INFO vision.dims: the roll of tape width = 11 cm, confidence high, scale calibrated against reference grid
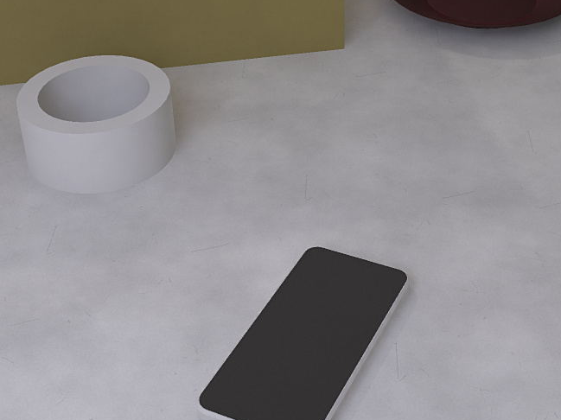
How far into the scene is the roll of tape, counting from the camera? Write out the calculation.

Physical size = 11.0 cm, as given
Edges: (22, 135), (172, 113)
Size in pixels = √((172 - 22)² + (135 - 113)²) = 152 px
Focal length ≈ 1080 px
Depth = focal length × physical size / size in pixels = 1080 × 11.0 / 152 = 78.2 cm
